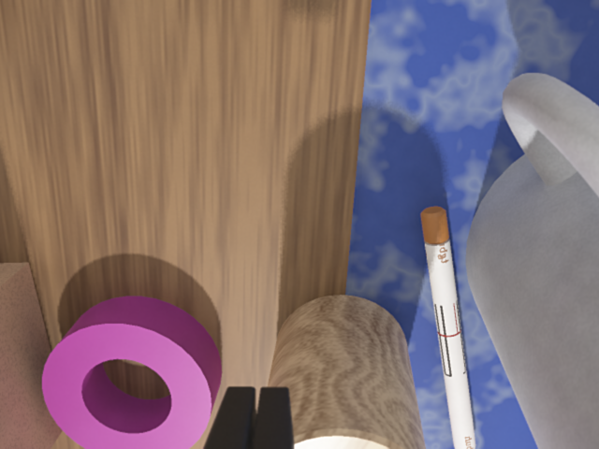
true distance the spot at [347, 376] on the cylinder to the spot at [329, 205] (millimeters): 59
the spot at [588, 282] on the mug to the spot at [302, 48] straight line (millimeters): 105
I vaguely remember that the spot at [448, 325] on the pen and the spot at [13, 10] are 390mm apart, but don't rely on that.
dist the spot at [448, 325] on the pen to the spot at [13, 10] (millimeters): 172
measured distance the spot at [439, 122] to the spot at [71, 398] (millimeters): 158
